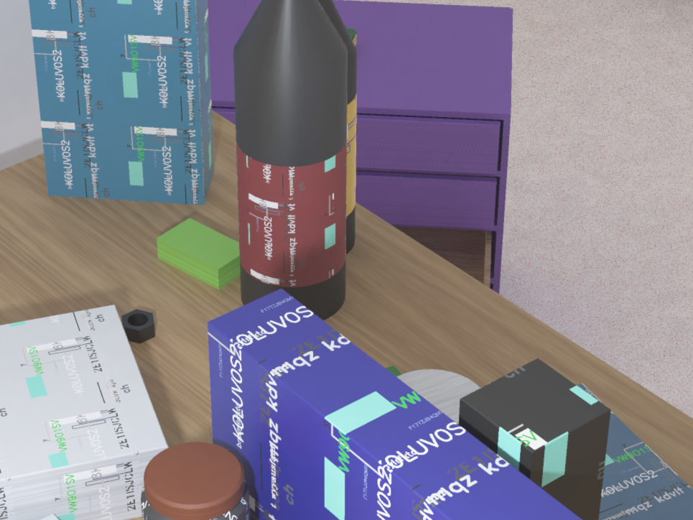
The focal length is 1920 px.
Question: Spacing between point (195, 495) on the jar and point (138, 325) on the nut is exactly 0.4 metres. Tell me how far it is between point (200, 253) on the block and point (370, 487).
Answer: Around 0.555 metres

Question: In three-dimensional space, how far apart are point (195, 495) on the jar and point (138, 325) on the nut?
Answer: 0.4 metres

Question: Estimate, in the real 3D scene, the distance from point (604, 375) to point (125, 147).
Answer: Around 0.527 metres

